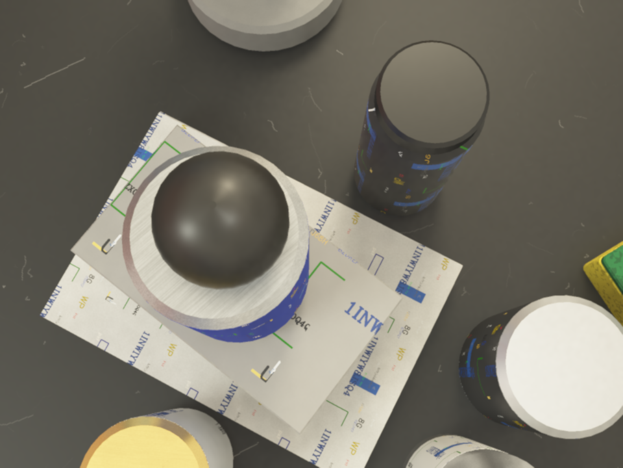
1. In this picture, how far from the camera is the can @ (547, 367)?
Around 39.5 cm
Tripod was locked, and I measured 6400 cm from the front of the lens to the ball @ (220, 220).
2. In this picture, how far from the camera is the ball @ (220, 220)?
About 24.8 cm, going by the photo. Is 6400 cm a typo?
